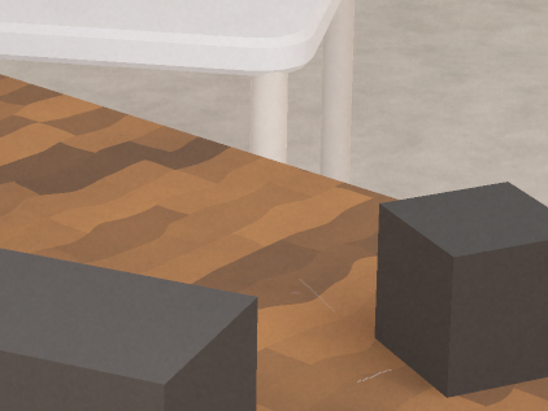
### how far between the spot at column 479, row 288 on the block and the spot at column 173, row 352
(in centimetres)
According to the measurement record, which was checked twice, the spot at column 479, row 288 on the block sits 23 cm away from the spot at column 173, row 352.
23 cm

